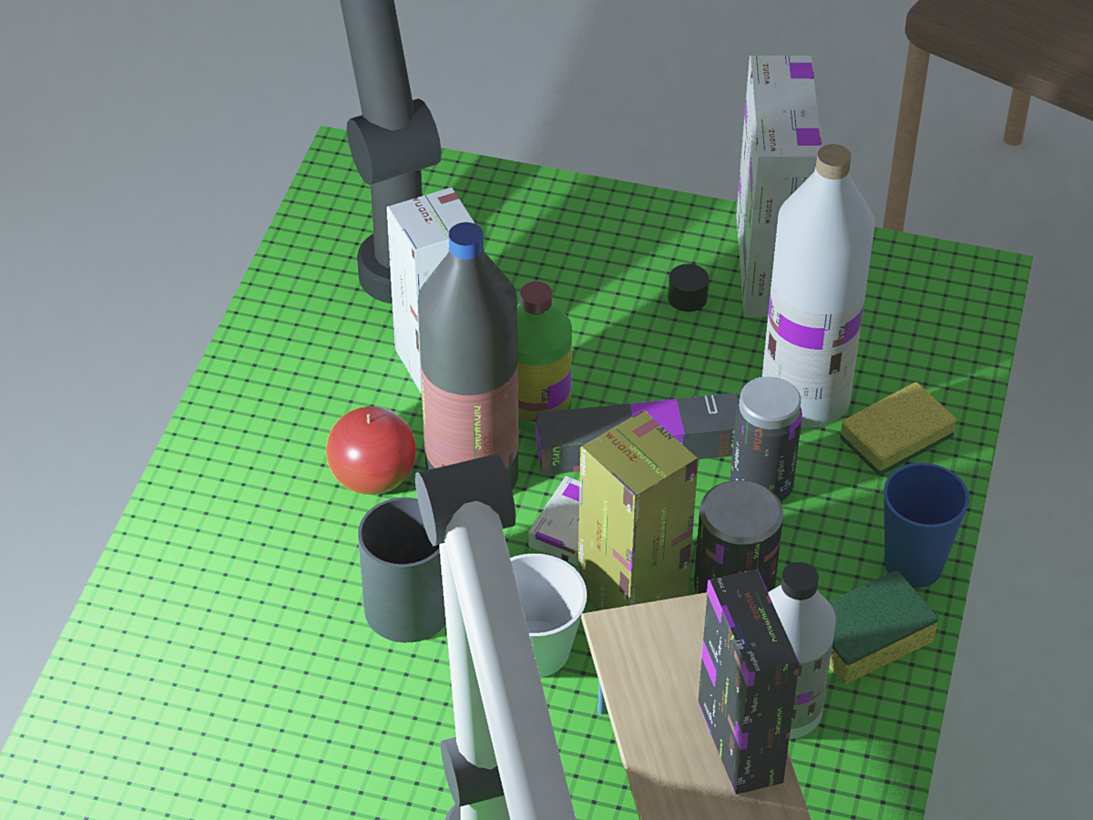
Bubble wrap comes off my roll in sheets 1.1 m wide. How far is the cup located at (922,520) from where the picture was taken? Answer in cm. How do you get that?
Physical size ~ 6.7 cm
Edge pixels: (884, 525), (960, 525)
Apparent size = 960 - 884 = 76 px
Focal length ~ 2440 px
Depth = focal length * physical size / apparent size = 2440 * 6.7 / 76 = 215.1 cm
